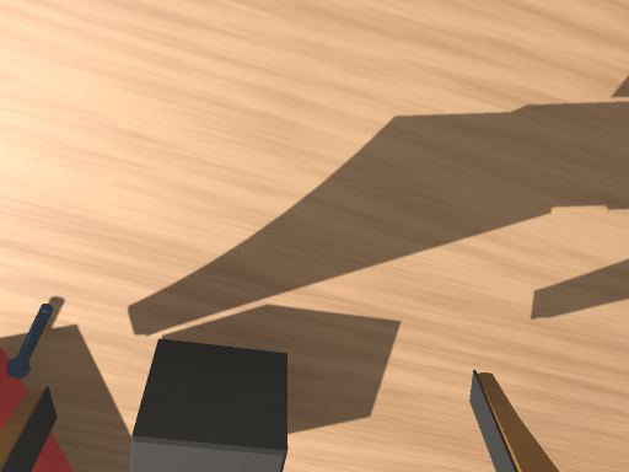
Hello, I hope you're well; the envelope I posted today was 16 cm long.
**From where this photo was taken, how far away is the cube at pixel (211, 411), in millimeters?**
135

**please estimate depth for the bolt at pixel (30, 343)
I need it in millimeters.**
147

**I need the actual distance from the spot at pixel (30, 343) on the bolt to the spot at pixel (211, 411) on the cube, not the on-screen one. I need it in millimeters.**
49

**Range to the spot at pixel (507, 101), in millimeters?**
126

